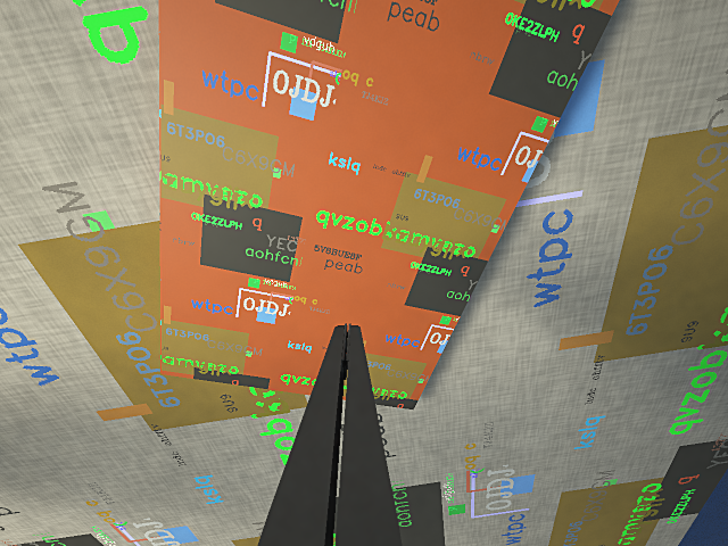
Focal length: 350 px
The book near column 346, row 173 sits 16.1 centimetres from the camera.
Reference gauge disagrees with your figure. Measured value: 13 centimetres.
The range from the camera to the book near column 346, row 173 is 13 centimetres.
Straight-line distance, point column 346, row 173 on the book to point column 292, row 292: 5.8 centimetres.
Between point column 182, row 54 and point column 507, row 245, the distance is 14.6 centimetres.
